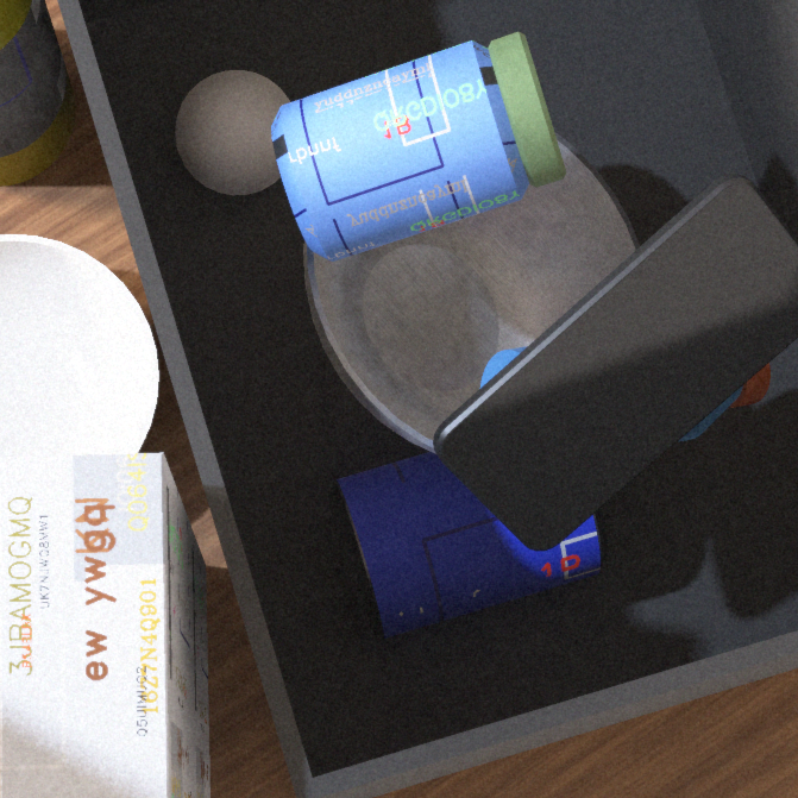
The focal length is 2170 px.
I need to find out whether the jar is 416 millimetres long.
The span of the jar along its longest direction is 103 millimetres.
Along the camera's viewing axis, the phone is 845 millimetres out.
